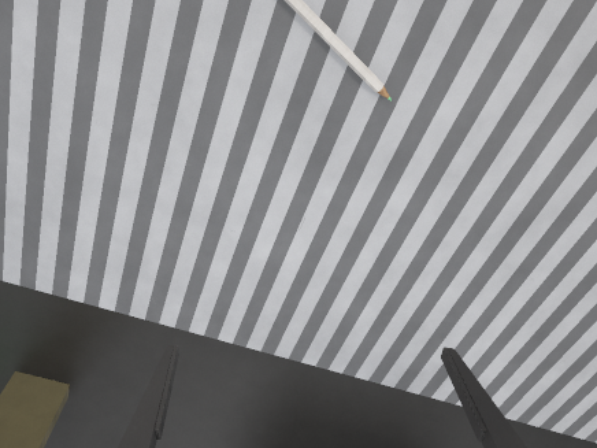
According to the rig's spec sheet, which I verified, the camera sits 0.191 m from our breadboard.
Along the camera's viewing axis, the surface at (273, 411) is 1.67 m out.
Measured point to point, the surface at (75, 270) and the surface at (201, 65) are 0.232 m apart.
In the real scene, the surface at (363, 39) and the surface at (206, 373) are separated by 1.429 m, point to point.
